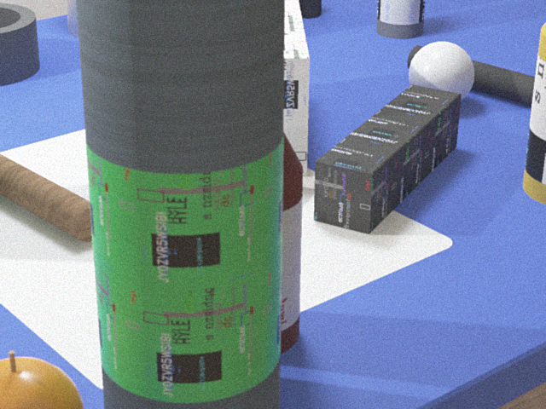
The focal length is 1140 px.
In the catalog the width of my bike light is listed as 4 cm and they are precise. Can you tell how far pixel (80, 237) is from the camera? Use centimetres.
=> 73.2 cm
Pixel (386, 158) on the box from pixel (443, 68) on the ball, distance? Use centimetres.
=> 20.4 cm
